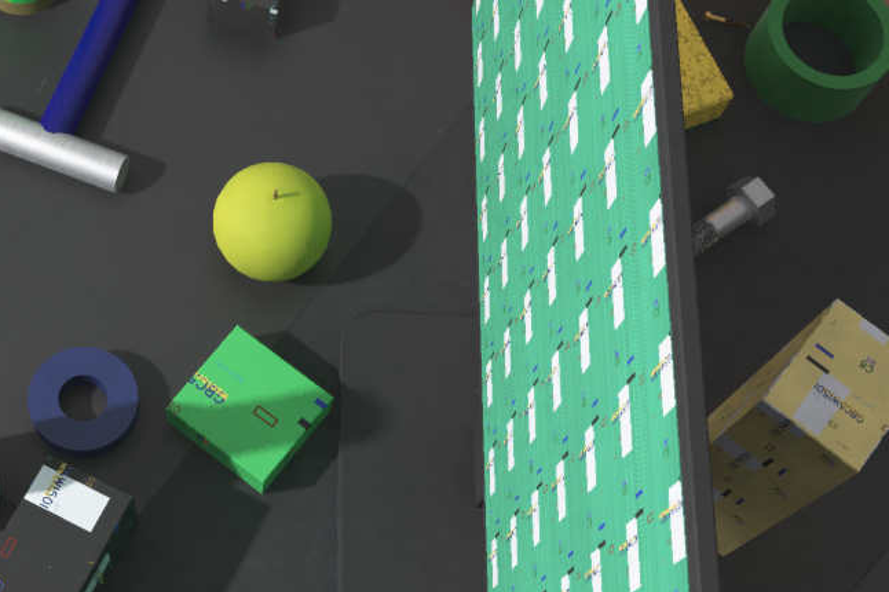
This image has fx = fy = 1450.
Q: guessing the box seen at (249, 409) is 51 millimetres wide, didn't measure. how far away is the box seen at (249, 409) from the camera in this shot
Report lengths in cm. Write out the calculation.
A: Physical span ≈ 8.2 cm
Endpoints: (200, 370), (299, 447)
Apparent span = √((299 - 200)² + (447 - 370)²) = 125 px
Depth = focal length · physical span / apparent span = 1450 · 8.2 / 125 = 95.1 cm
